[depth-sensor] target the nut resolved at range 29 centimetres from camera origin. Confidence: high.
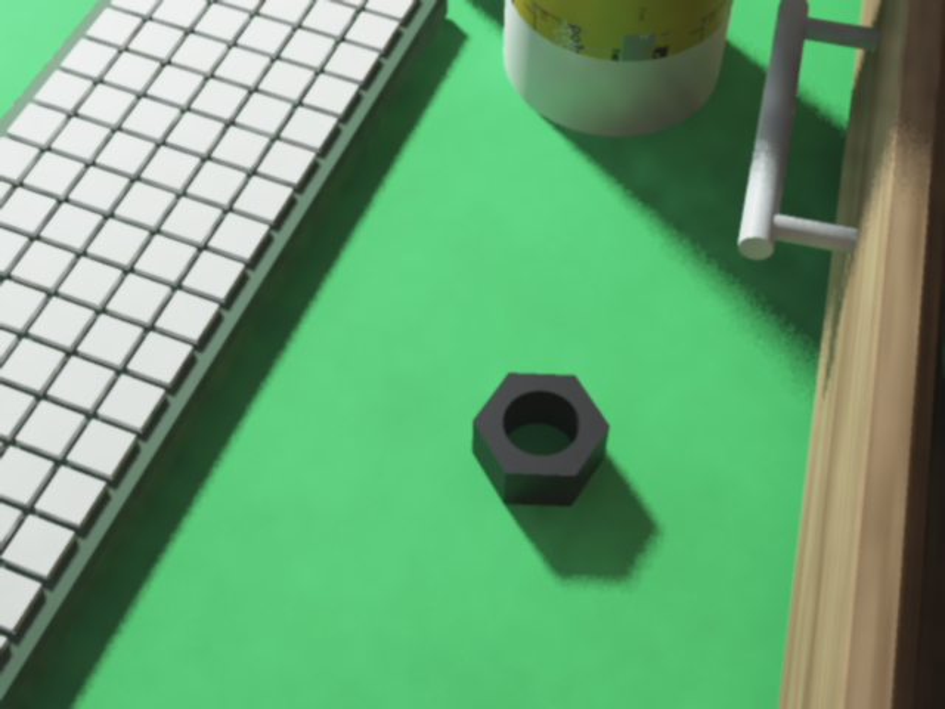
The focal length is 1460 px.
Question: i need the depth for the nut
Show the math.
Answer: Depth: about 29.0 cm (as stated)
There's nothing to calculate: the depth is 29.0 cm.
